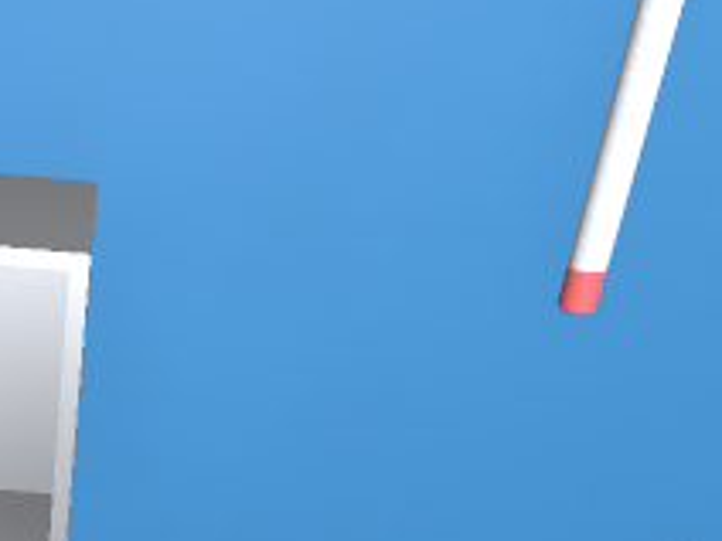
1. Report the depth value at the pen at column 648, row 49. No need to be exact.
28 cm.
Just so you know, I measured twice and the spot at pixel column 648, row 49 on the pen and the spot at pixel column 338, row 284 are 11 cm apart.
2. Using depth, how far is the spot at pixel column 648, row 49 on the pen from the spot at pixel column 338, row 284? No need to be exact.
Straight line: 11 cm.
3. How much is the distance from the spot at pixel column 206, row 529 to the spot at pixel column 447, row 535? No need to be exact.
I get 9 cm.
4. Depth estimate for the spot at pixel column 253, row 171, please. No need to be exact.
The depth is 29 cm.
